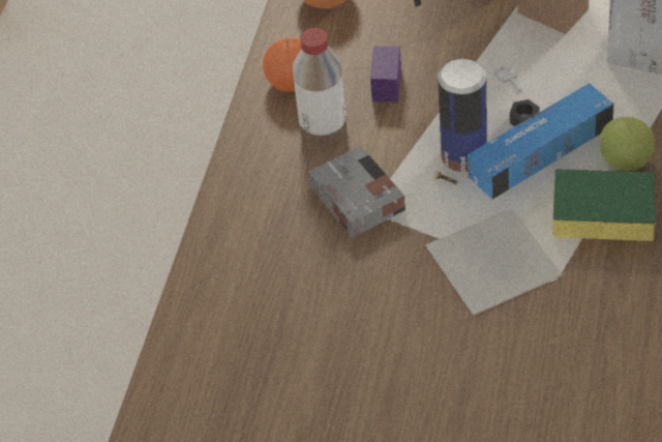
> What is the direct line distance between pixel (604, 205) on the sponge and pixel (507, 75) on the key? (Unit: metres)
approx 0.26 m
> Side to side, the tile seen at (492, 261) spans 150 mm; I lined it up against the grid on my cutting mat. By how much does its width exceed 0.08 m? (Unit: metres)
That would be 0.07 m.
